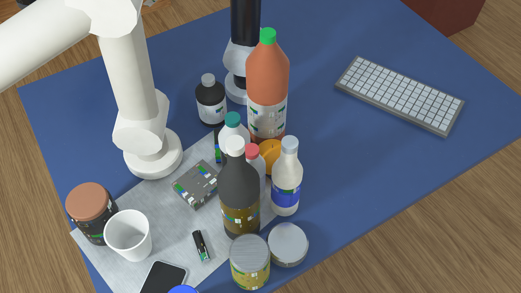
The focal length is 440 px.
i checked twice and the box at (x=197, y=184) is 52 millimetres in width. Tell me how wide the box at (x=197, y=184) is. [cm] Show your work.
Real size ≈ 5.2 cm, as given
There's nothing to calculate: the width is 5.2 cm.
